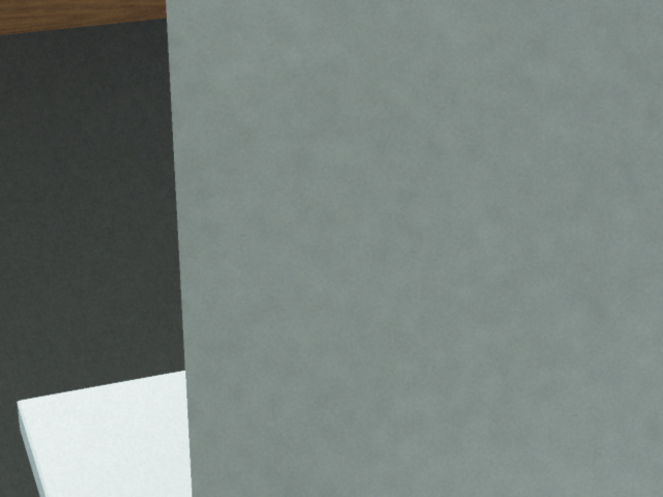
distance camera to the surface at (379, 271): 73.7 centimeters.
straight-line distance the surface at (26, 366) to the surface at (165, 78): 126 centimeters.
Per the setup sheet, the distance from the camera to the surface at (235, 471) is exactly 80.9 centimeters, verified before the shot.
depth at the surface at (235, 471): 80.9 centimeters.
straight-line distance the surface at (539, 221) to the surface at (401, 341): 9 centimeters.
